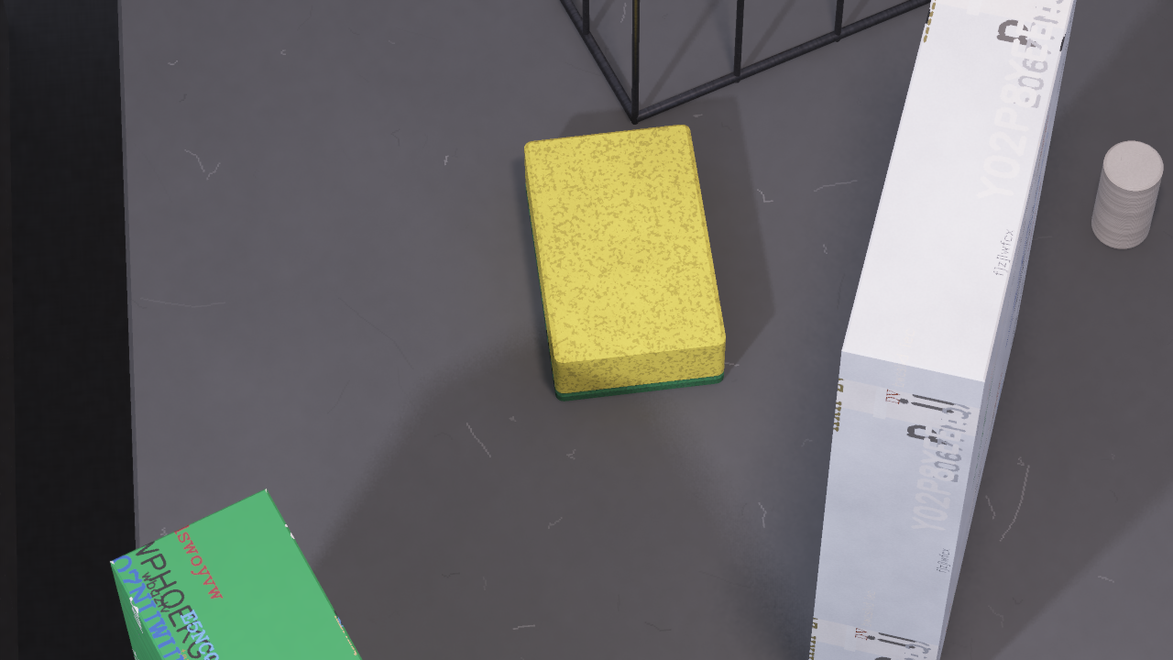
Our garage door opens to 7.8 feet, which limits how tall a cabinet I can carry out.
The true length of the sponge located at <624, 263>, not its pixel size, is 0.4 feet.
